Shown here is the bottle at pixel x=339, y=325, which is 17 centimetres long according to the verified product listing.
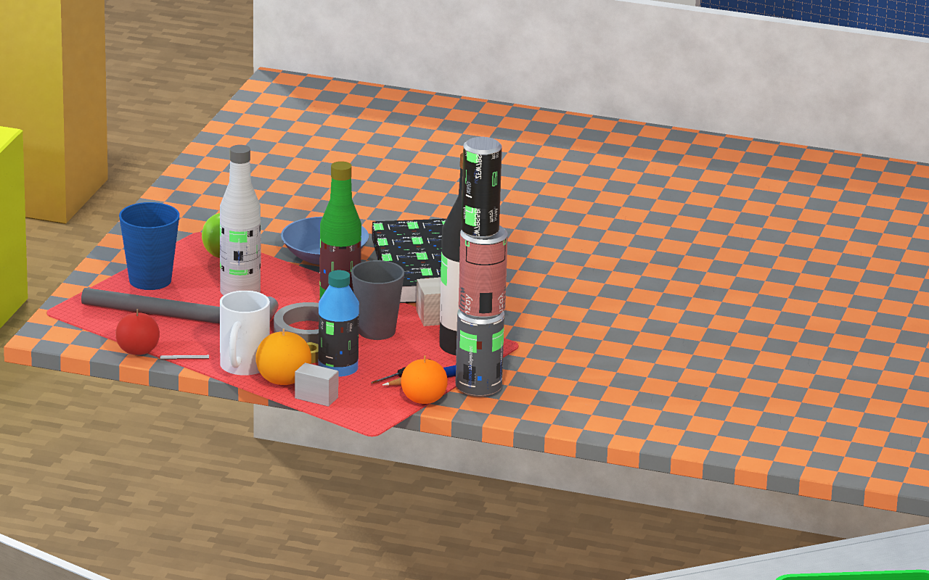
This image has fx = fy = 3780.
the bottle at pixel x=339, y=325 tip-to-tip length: 17 centimetres
